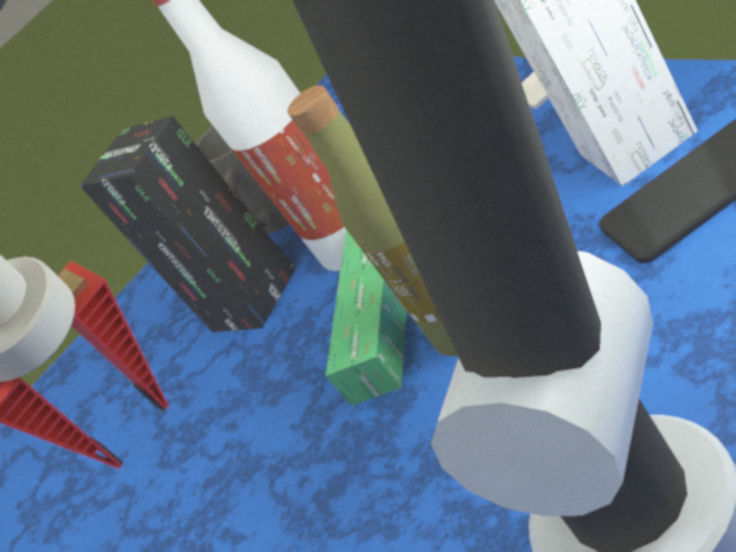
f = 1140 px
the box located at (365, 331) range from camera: 34.5 in
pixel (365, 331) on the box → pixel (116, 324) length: 9.1 in
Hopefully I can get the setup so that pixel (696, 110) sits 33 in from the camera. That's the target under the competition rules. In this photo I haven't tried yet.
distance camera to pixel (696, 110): 36.1 in
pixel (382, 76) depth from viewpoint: 16.5 in
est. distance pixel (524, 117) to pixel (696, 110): 19.8 in
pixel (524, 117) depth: 18.1 in
